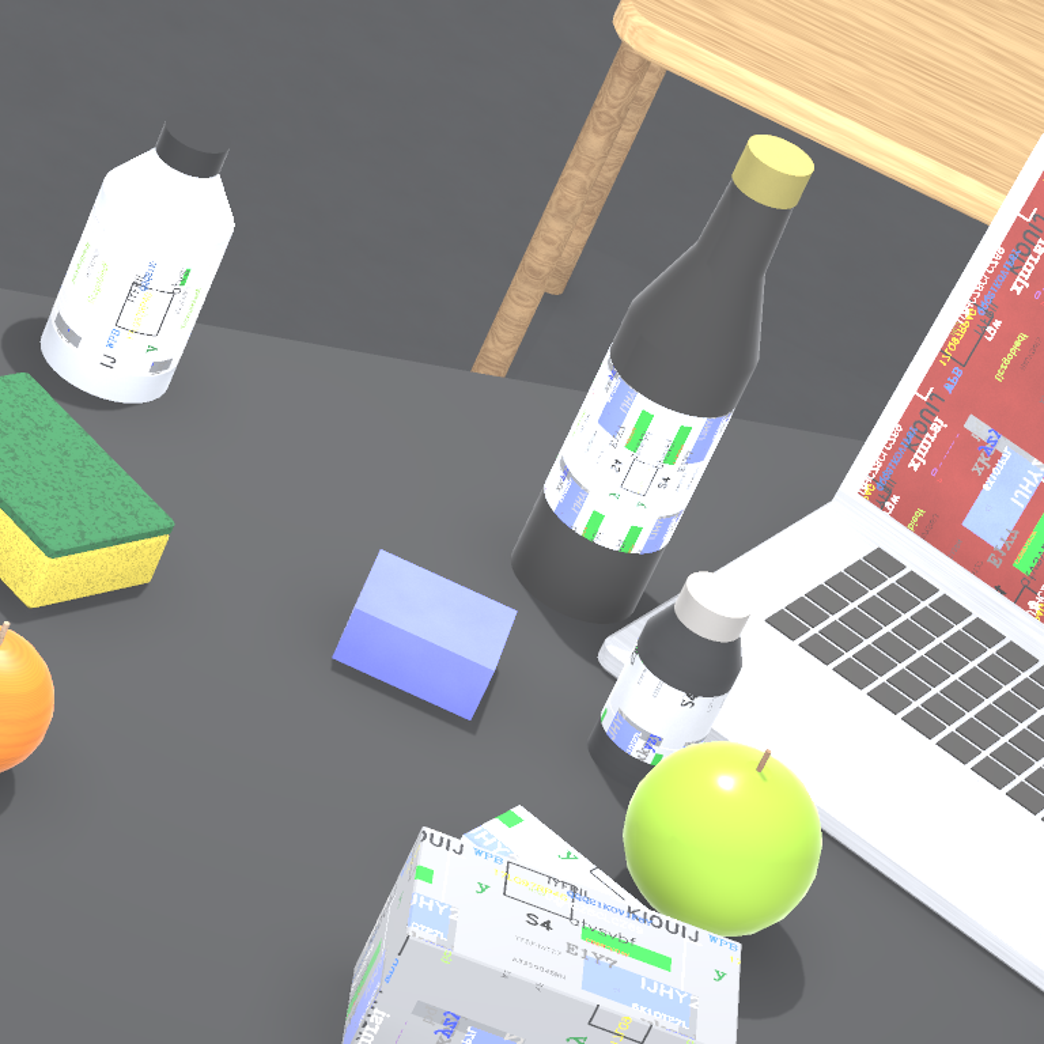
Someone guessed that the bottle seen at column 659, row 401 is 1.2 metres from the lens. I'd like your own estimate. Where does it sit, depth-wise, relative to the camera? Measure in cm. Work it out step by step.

Physical size ≈ 5.9 cm
Edge pixels: (610, 345), (734, 407)
Apparent size = √((734 - 610)² + (407 - 345)²) = 139 px
Focal length ≈ 4750 px
Depth = focal length × physical size / apparent size = 4750 × 5.9 / 139 = 201.6 cm
